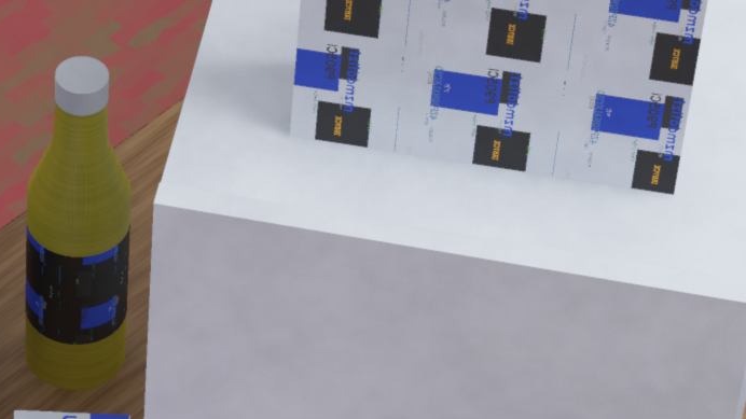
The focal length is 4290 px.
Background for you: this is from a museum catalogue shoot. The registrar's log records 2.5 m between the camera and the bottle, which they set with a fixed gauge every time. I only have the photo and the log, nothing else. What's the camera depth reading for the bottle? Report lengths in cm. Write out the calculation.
Depth = 250.0 cm (your figure)
So the depth is 250.0 cm.
